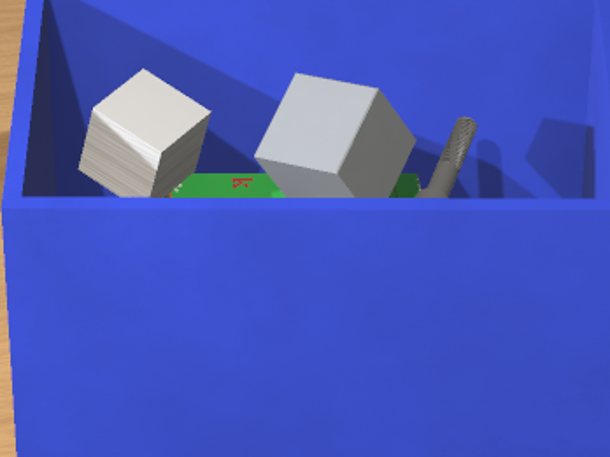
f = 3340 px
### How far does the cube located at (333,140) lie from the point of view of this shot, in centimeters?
~163 cm

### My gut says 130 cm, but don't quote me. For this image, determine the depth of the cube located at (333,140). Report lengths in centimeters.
~163 cm

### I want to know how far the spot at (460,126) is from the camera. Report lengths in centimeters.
~172 cm

